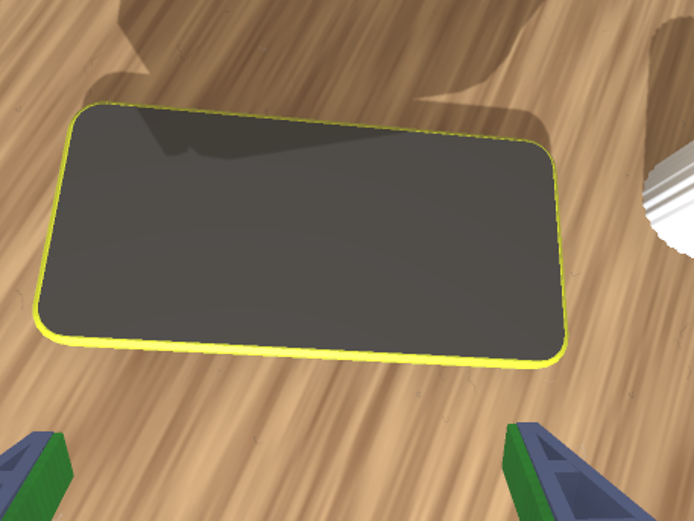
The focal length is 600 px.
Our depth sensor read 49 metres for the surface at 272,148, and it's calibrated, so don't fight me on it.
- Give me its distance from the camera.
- It looks closer to 0.185 metres, so I'd double-check that 49 metres.
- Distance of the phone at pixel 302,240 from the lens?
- 0.178 metres.
